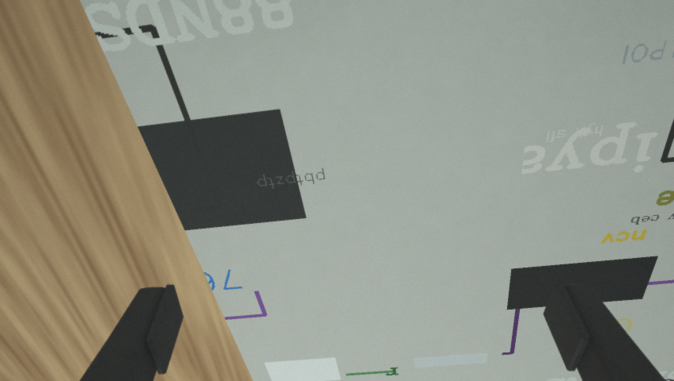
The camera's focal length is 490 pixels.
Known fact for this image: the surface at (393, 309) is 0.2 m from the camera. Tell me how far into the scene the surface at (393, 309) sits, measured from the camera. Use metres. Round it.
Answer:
Depth: 0.2 m.
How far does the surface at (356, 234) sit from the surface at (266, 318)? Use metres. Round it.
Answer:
Straight line: 0.06 m.
